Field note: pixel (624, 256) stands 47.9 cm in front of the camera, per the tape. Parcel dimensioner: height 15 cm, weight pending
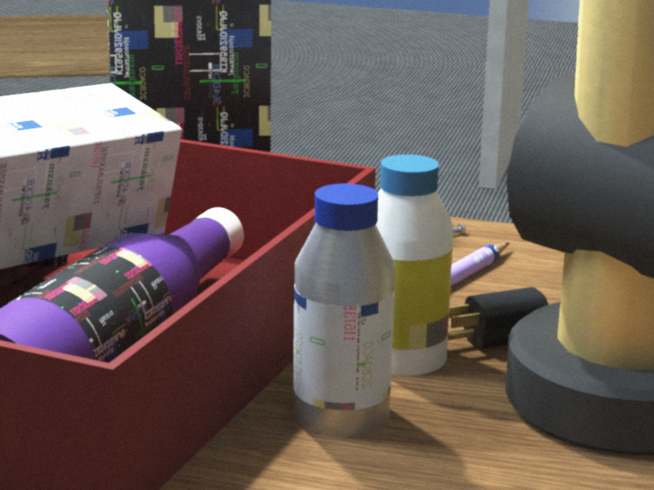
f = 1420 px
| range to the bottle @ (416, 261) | 53 cm |
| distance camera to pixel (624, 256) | 47.9 cm |
